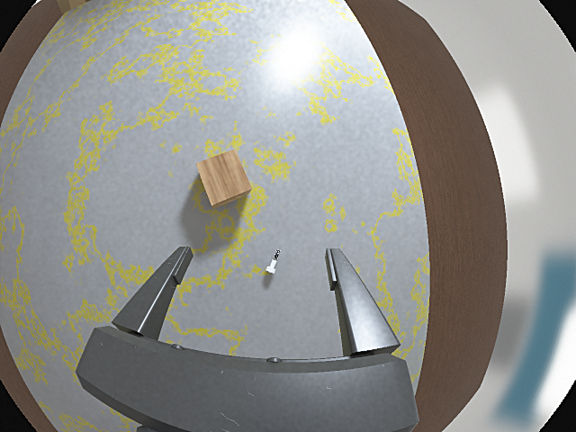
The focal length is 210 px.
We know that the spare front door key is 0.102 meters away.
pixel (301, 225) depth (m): 0.233
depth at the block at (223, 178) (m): 0.185
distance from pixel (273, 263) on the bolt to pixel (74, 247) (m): 0.243
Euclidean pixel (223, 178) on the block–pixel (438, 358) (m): 2.399
